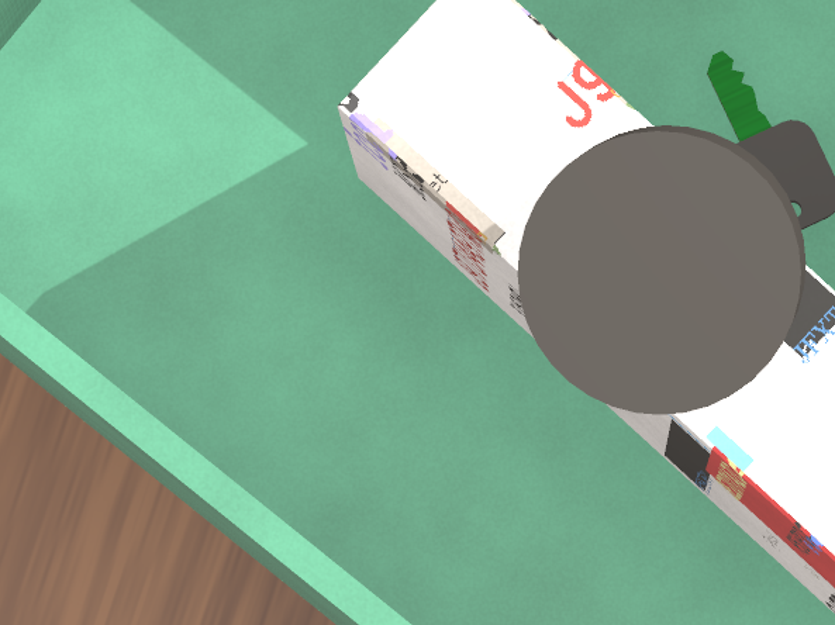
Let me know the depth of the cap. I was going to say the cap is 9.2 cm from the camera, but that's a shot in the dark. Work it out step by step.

Physical size ≈ 5.7 cm
Endpoints: (559, 372), (765, 166)
Apparent size = √((765 - 559)² + (372 - 166)²) = 291 px
Focal length ≈ 4650 px
Distance = focal length × physical size / apparent size = 4650 × 5.7 / 291 = 91.1 cm
